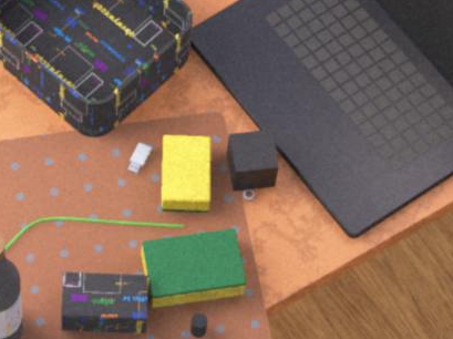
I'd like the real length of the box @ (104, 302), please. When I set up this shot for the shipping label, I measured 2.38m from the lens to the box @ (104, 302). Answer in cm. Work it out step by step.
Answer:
Distance = 238.0 cm (as stated)
Opposite edges: (62, 301), (147, 304)
Span in the image = sqrt((147 - 62)^2 + (304 - 301)^2) = 85 px
Focal length ≈ 2160 px
Real span = distance * span in the image / focal length = 238.0 * 85 / 2160 = 9.4 cm
